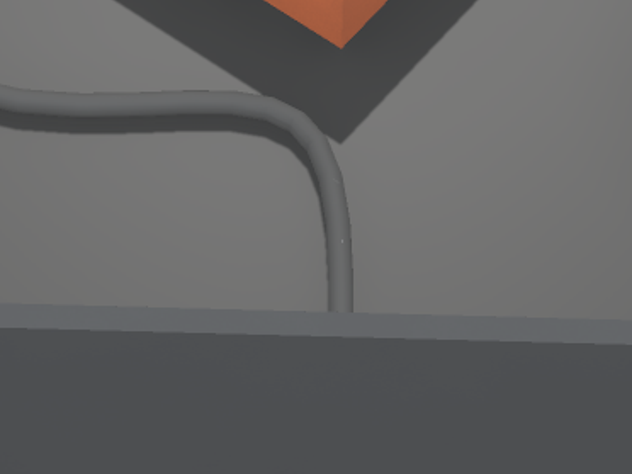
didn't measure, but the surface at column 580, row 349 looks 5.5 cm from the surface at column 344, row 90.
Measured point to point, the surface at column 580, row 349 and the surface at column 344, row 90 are 19.1 cm apart.
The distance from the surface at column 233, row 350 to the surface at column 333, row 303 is 13.8 cm.
